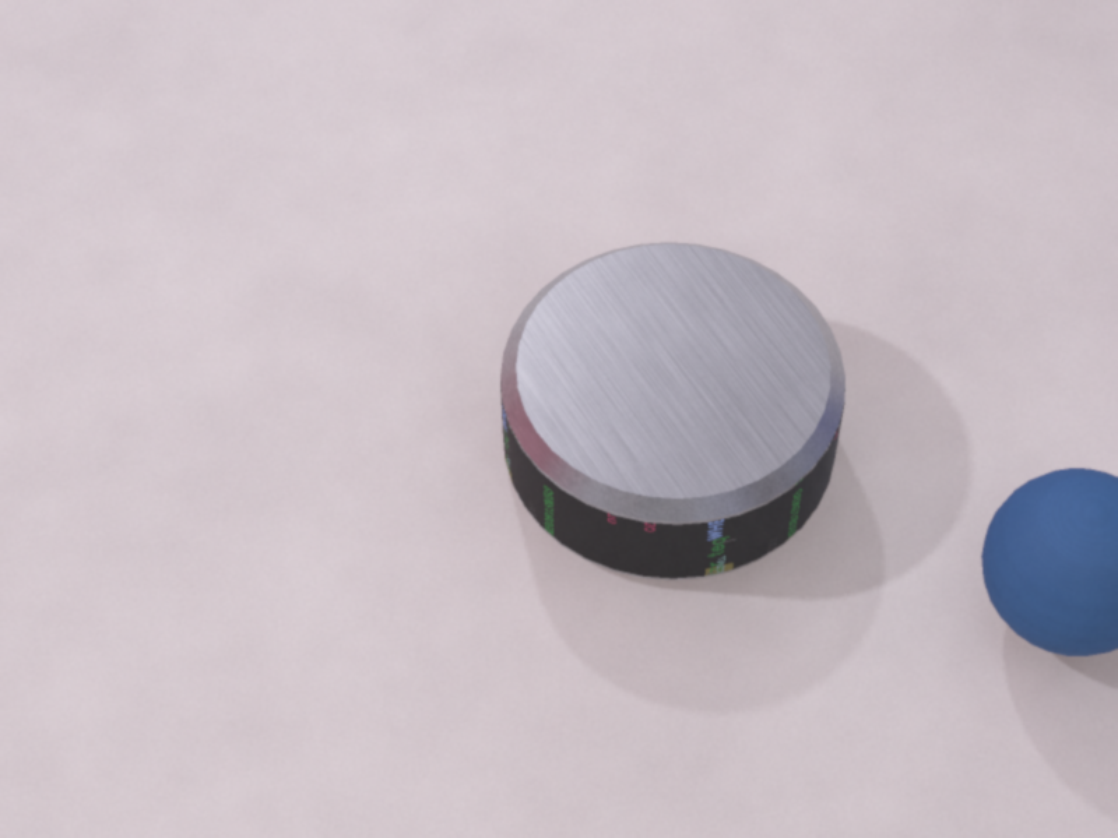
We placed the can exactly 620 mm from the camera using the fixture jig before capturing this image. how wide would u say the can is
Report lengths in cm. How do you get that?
Distance from the camera ≈ 62.0 cm (as stated)
Edges: (502, 411), (841, 411)
Span in the image = 841 − 502 = 339 px
Focal length ≈ 2210 px
Actual span = distance from the camera × span in the image ÷ focal length = 62.0 × 339 ÷ 2210 = 9.5 cm
